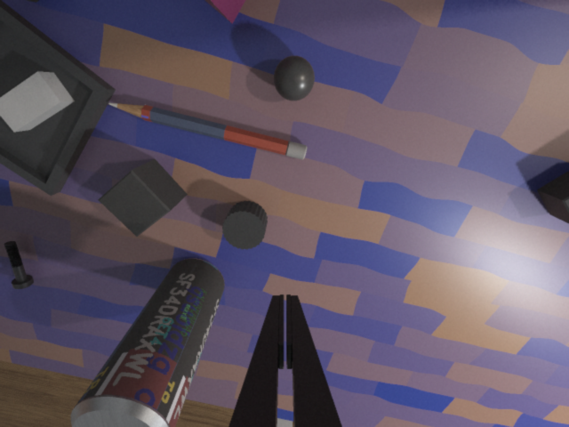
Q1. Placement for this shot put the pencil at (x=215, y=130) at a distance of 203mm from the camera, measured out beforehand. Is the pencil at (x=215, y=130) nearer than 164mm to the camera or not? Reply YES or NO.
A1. NO

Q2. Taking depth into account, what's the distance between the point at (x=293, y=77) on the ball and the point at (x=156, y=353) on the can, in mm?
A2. 184mm

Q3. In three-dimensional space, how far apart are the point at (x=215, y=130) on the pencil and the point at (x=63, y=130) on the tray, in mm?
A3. 119mm

